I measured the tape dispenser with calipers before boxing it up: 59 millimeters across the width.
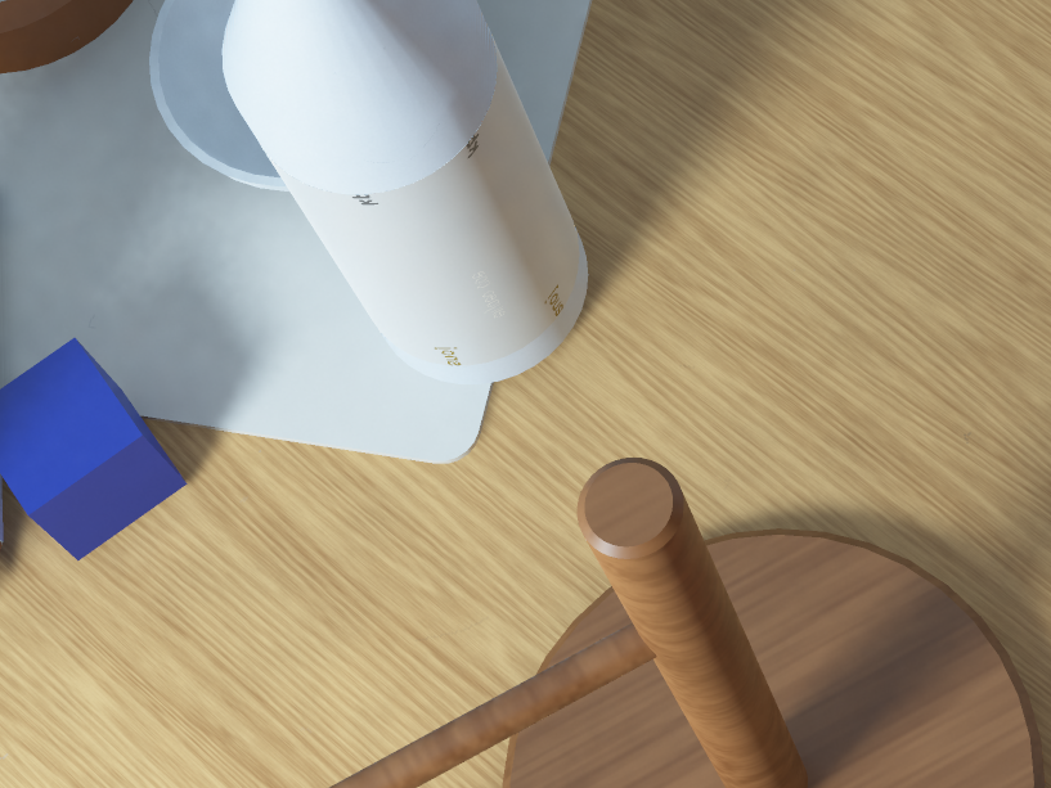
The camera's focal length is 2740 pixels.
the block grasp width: 43 millimeters.
